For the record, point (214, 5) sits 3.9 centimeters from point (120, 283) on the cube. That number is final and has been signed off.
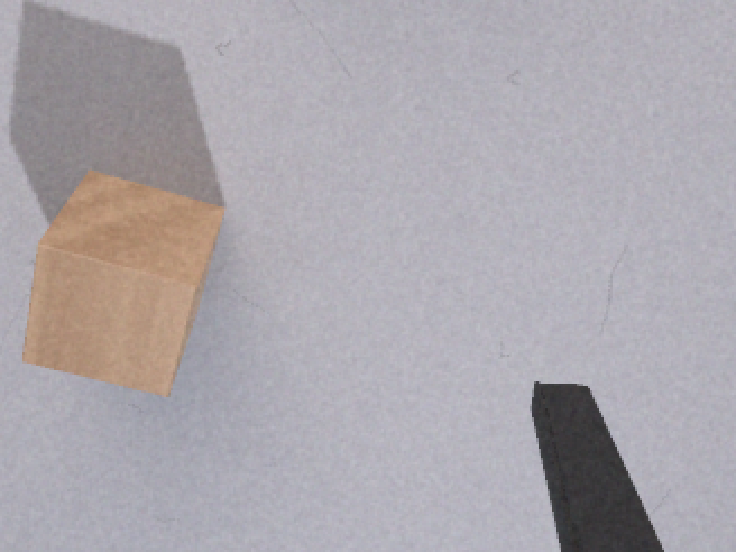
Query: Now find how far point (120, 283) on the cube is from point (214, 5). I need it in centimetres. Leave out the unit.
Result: 3.9
